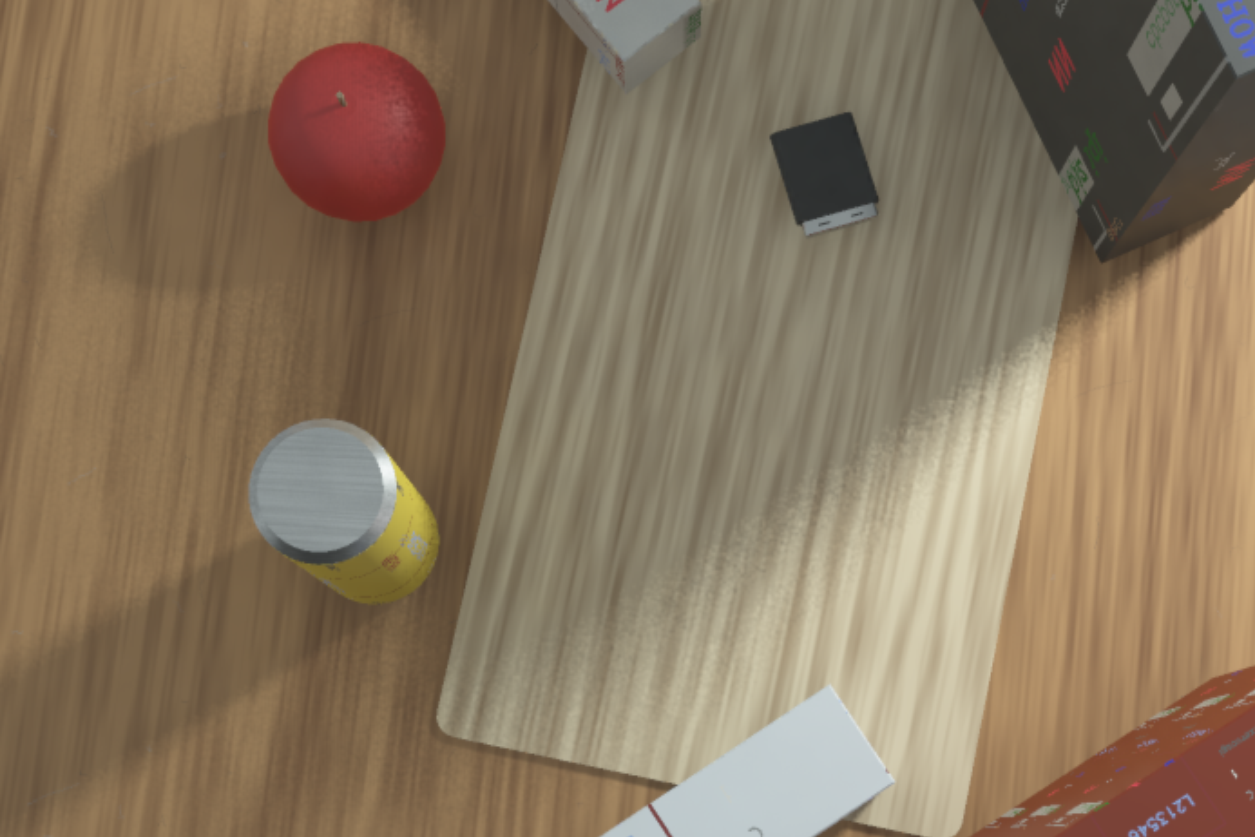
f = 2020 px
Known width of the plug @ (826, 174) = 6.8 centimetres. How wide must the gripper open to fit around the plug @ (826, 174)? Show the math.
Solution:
Actual size = 6.8 cm (given)
Answer: 6.8 cm
